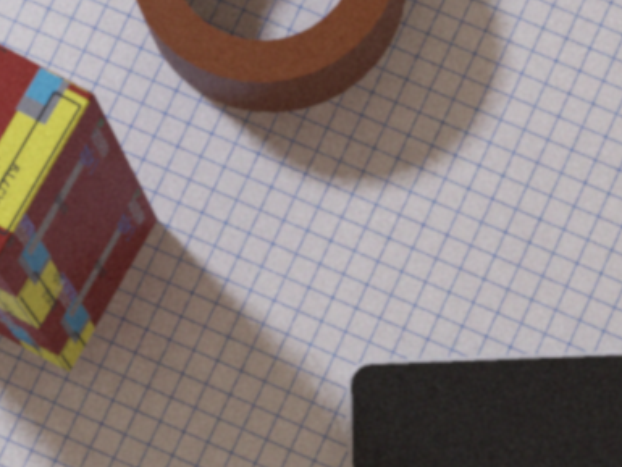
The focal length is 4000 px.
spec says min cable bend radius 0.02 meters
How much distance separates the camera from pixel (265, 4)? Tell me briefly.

It's roughly 1.67 meters from the lens.

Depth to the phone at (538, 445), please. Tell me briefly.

Its depth is about 1.61 meters.

